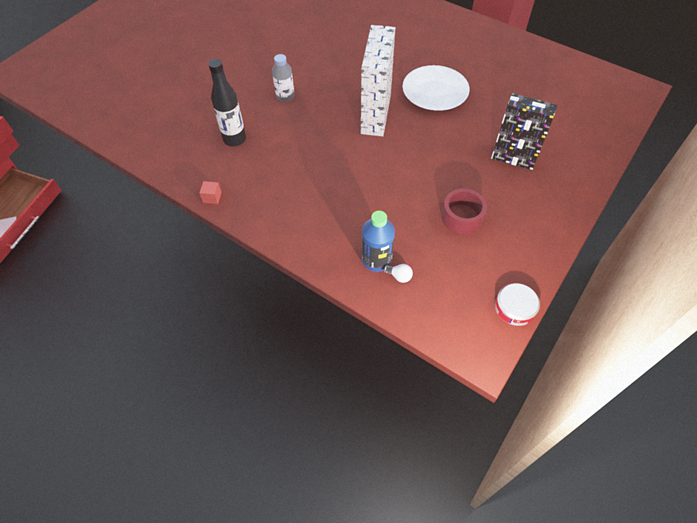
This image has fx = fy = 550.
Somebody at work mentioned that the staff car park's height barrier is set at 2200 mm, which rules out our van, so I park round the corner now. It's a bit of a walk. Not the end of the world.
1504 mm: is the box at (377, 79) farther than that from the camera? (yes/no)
No
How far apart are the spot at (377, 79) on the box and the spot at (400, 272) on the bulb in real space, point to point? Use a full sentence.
Between the spot at (377, 79) on the box and the spot at (400, 272) on the bulb, the distance is 458 mm.
